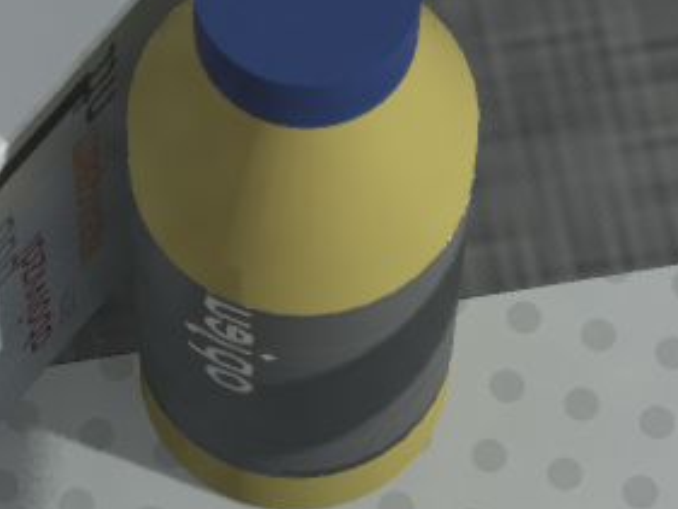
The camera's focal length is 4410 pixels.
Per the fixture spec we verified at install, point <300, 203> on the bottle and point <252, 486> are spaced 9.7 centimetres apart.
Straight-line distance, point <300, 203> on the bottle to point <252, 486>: 9.7 centimetres.
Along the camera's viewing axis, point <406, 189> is 59.6 centimetres out.
